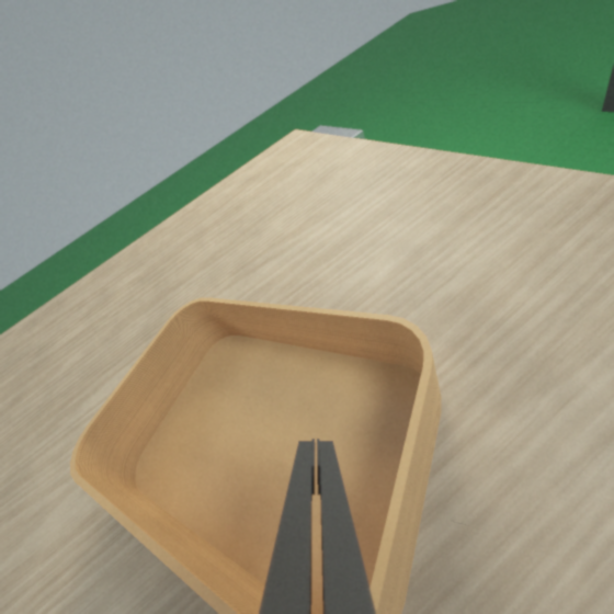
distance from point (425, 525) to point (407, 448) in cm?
Around 6.3 centimetres.
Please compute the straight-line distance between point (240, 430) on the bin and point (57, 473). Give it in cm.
Approximately 20.5 centimetres.
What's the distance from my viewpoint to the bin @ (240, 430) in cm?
That's 24.4 centimetres.
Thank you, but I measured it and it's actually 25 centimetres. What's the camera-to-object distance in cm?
You said it's 25 centimetres.
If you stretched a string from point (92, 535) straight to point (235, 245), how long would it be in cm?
35.4 centimetres
